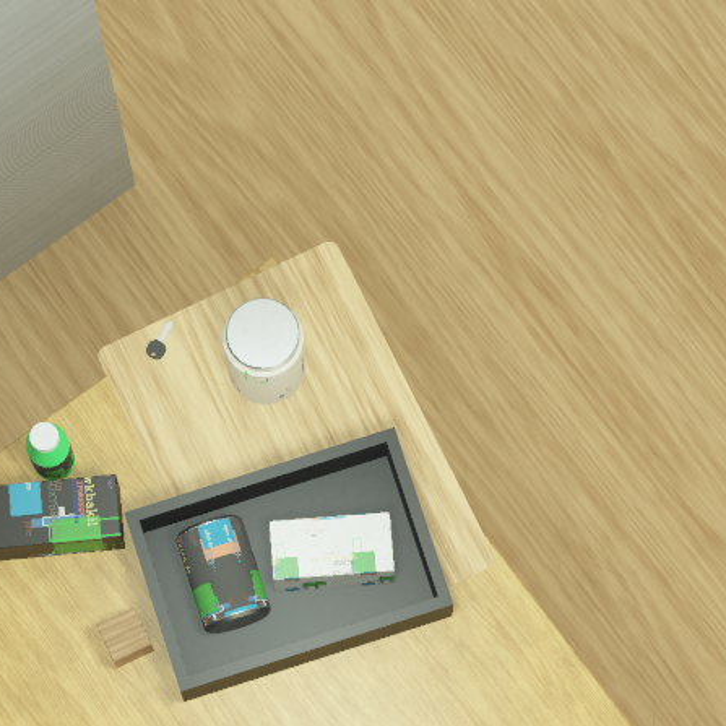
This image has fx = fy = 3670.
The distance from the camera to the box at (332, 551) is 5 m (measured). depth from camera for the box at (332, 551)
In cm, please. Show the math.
Depth ≈ 500.0 cm (given)
So the depth is 500.0 cm.
